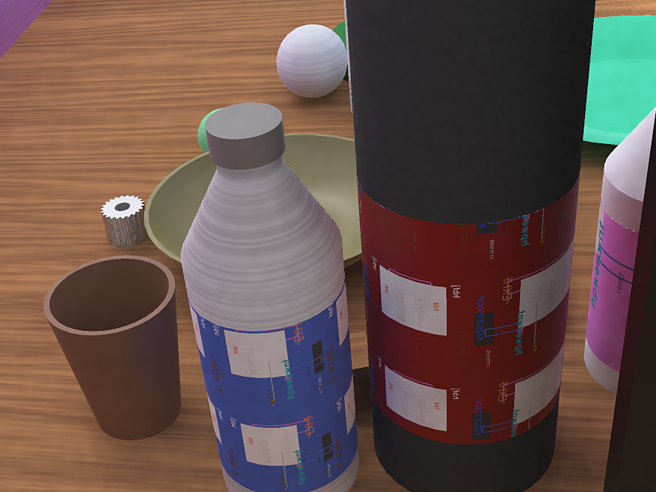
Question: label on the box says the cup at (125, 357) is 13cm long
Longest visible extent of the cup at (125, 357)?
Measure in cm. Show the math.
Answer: Physical size = 13.0 cm (from the question)
There's nothing to calculate: the length is 13.0 cm.
